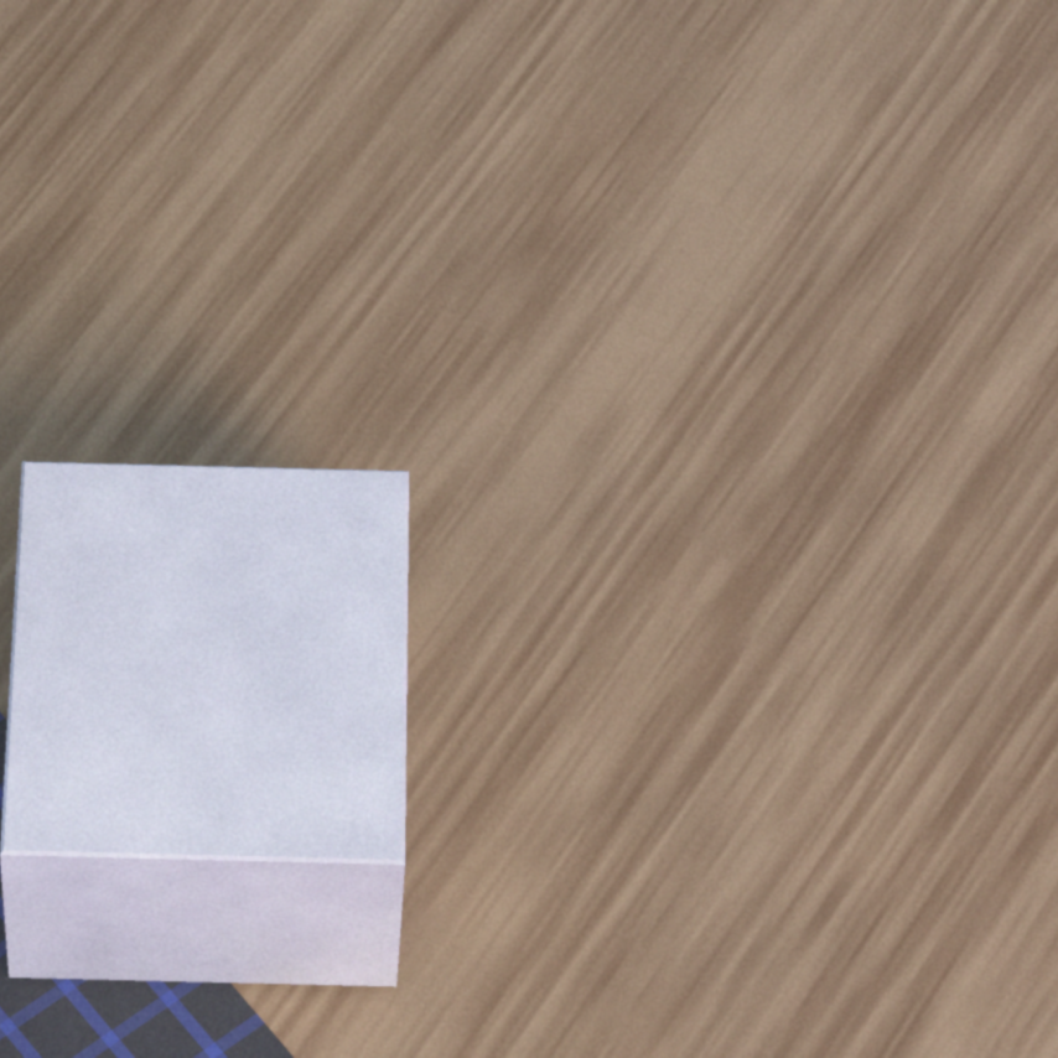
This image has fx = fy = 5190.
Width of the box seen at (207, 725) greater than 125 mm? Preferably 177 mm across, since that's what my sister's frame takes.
no
